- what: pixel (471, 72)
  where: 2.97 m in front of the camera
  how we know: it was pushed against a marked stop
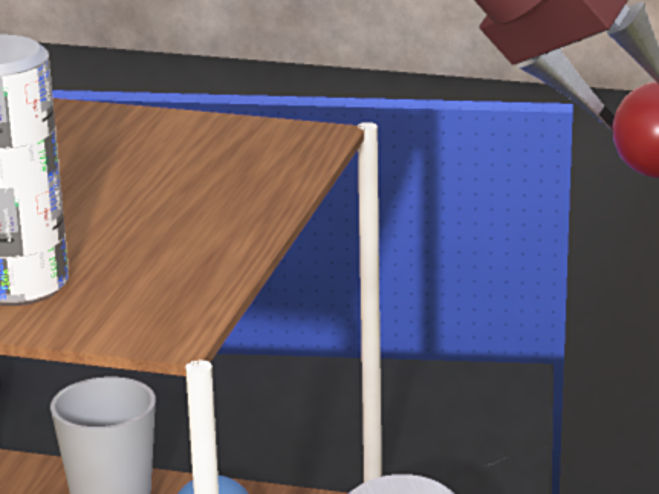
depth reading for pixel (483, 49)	2.95 m
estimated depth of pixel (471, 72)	2.97 m
